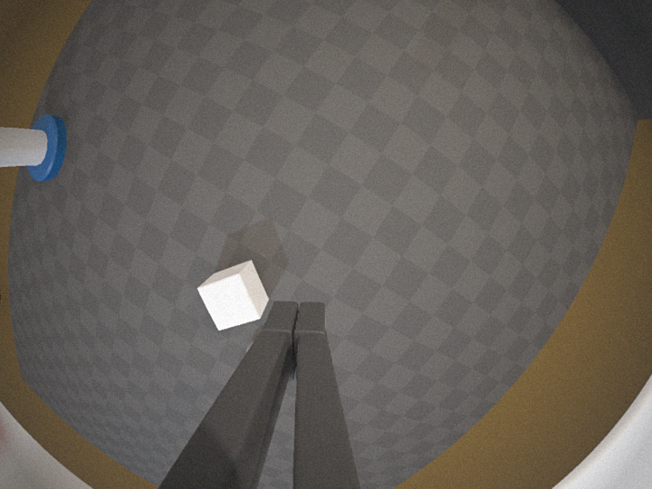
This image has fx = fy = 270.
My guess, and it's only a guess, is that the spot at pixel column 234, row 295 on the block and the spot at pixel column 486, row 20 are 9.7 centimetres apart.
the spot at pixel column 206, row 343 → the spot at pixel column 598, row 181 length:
55.2 centimetres
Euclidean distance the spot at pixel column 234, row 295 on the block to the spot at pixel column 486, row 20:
39.6 centimetres
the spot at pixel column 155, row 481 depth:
36.8 centimetres
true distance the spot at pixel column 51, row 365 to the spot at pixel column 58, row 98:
47.1 centimetres
